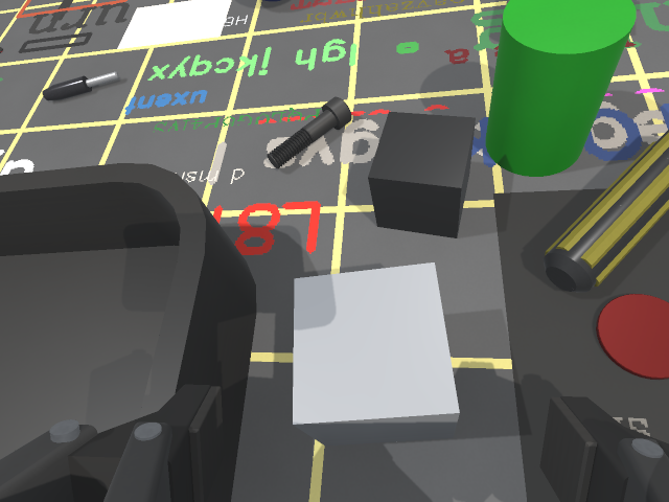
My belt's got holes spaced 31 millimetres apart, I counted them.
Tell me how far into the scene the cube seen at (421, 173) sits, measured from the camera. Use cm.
14.3 cm.
